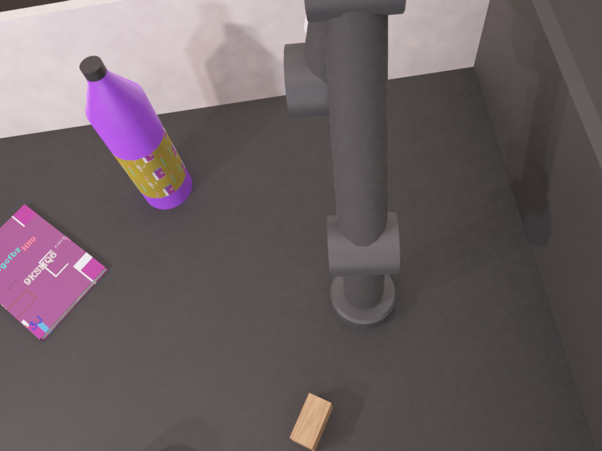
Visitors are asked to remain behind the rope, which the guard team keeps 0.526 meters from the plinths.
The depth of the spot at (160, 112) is 1.05 meters.
